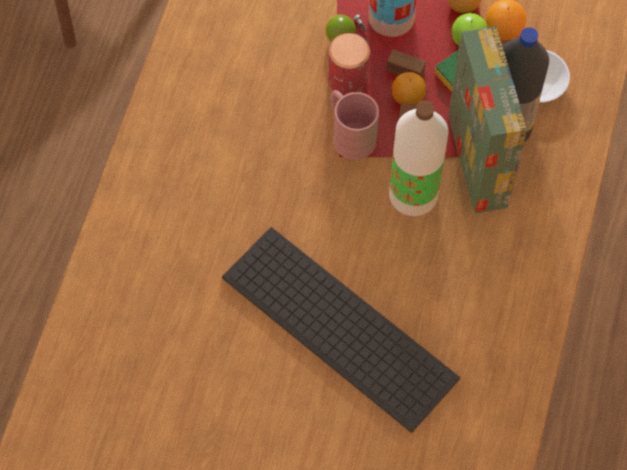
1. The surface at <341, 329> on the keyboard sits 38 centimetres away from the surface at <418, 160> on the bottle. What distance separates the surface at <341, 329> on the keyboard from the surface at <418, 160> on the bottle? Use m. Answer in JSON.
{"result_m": 0.38}
